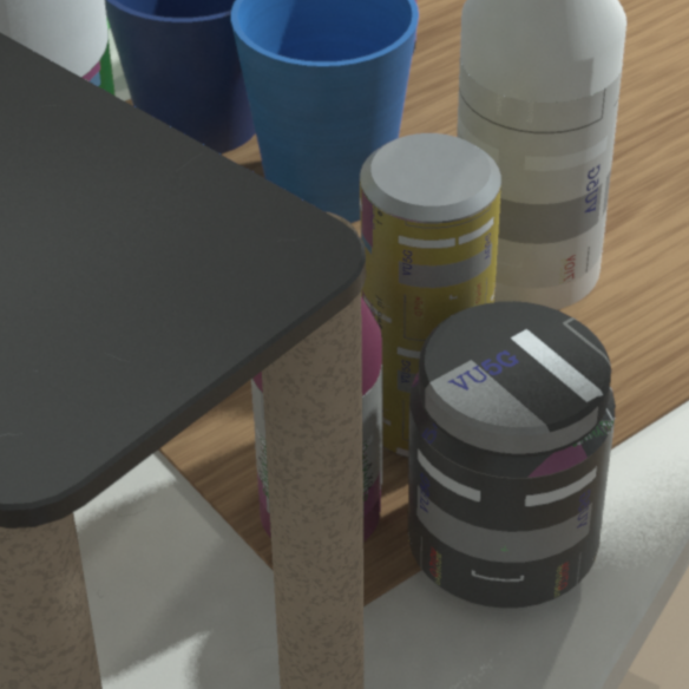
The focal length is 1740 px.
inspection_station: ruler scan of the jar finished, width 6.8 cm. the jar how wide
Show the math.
Real span = 6.8 cm (as stated)
There's nothing to calculate: the width is 6.8 cm.
